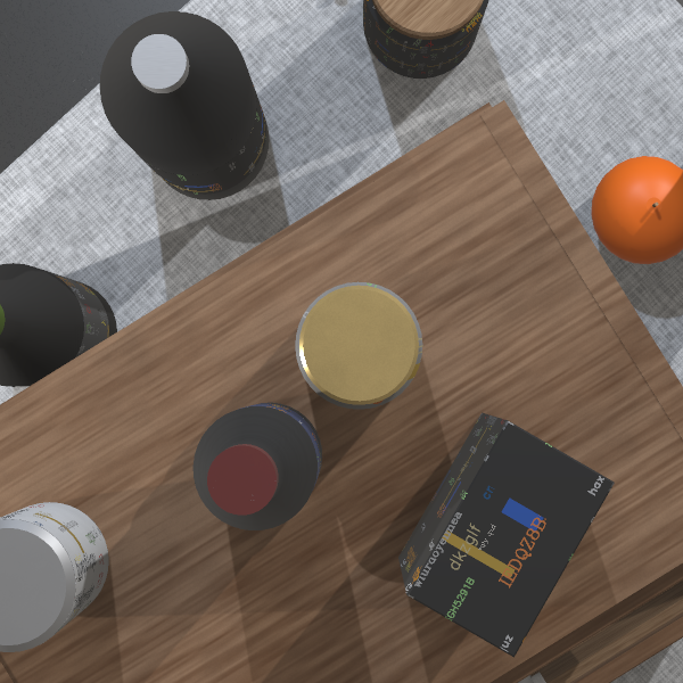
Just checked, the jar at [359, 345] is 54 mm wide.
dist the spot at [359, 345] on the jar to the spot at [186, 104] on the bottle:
159 mm
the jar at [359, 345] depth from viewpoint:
737 mm
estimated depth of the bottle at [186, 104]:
814 mm
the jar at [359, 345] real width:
54 mm
